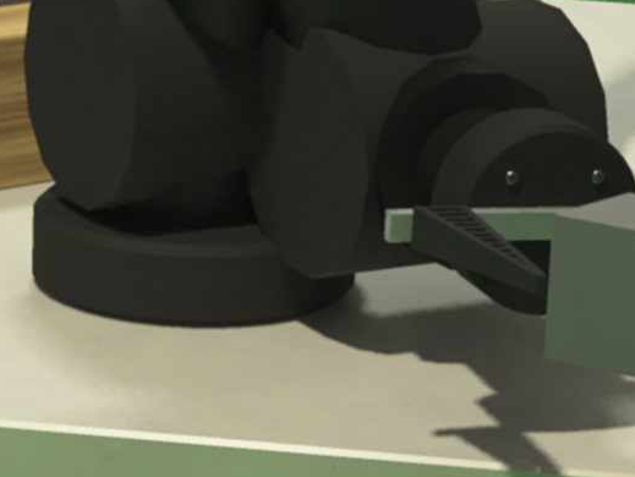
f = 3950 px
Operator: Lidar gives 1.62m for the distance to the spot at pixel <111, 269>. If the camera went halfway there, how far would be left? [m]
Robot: 0.81m
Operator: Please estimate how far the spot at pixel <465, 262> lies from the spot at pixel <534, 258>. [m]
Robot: approx. 0.06m
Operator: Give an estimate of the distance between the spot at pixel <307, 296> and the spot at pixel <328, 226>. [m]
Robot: approx. 0.06m
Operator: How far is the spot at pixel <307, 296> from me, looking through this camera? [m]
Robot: approx. 1.64m
